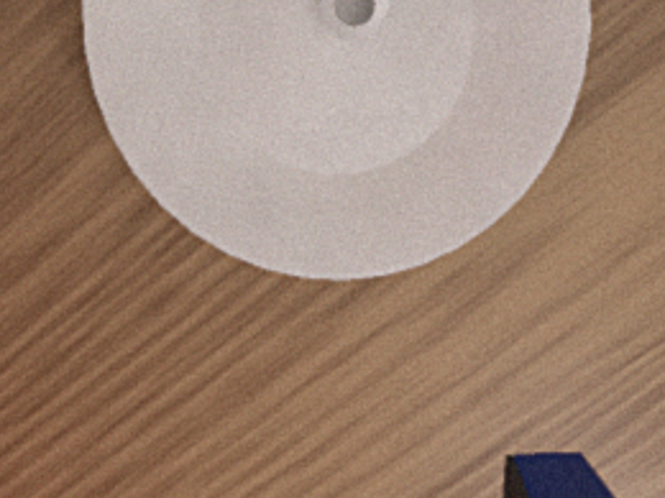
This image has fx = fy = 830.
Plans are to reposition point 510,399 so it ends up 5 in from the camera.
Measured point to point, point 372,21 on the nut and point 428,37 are 1 in apart.
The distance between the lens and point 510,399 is 16 in.
